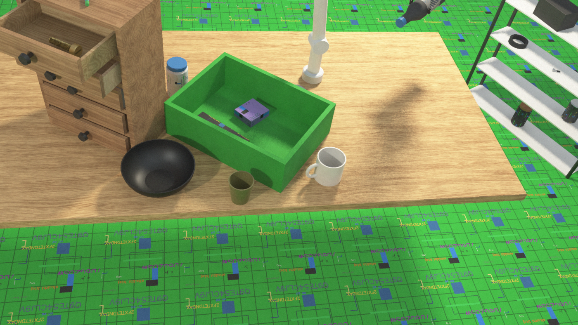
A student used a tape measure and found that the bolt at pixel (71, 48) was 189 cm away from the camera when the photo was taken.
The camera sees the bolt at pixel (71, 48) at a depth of 189 cm.
